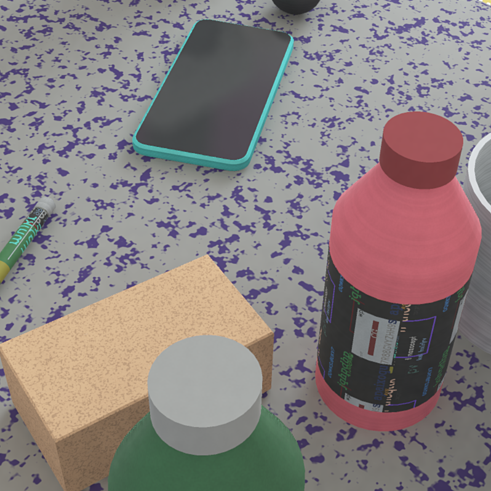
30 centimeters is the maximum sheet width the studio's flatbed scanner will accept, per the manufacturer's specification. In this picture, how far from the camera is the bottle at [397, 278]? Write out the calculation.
Real size: about 5.8 cm
Edge pixels: (328, 253), (467, 289)
Size in the image = sqrt((467 - 328)^2 + (289 - 253)^2) = 144 px
Focal length: about 930 px
Distance from the camera = focal length * real size / size in the image = 930 * 5.8 / 144 = 37.5 cm
